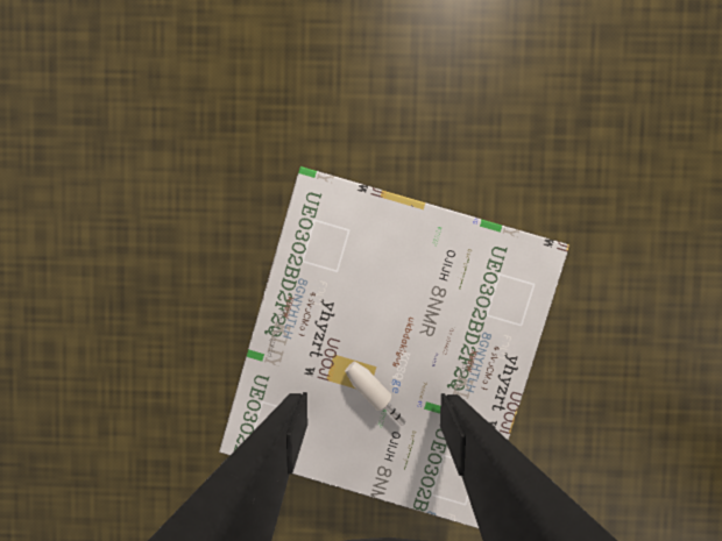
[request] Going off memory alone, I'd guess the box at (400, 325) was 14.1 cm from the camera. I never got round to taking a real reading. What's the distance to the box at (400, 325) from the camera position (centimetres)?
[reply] 14.3 cm
